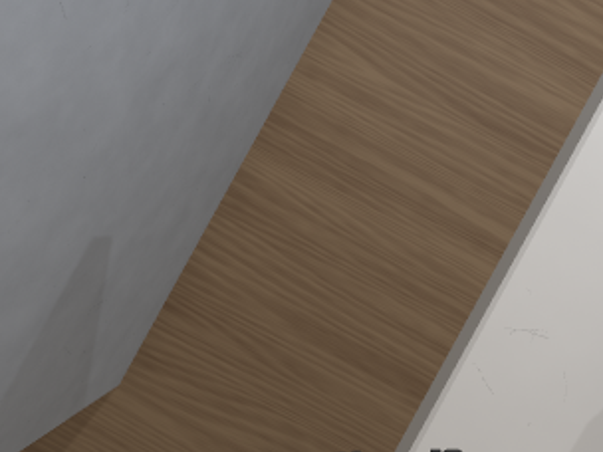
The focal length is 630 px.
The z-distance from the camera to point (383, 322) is 1.068 m.
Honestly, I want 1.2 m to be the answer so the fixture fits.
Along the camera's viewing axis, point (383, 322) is 1.068 m out.
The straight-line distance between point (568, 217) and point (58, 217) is 0.468 m.
